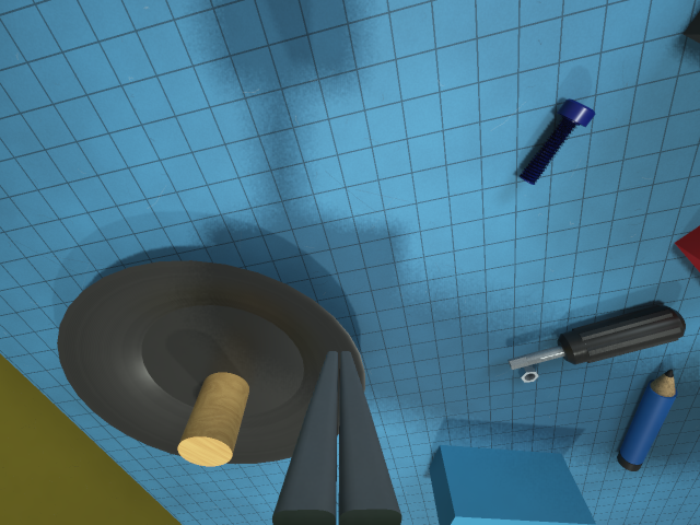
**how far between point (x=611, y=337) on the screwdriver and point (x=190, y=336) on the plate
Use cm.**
23.5 cm

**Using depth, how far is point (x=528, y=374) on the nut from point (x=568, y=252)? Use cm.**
9.2 cm

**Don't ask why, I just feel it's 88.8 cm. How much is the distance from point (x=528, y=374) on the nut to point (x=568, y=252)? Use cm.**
9.2 cm

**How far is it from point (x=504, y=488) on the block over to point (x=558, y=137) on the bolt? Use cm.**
24.1 cm

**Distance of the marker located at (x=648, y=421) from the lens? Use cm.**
24.8 cm

